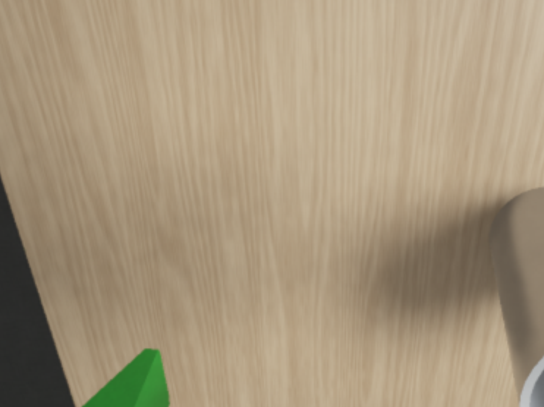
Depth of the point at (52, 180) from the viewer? The camera is 27.6 cm from the point at (52, 180).
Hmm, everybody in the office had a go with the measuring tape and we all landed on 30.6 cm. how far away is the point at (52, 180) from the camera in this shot According to the information above, 30.6 cm.
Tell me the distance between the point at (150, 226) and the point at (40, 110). Straight line: 7.7 cm.
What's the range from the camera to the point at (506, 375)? 32.7 cm from the camera.
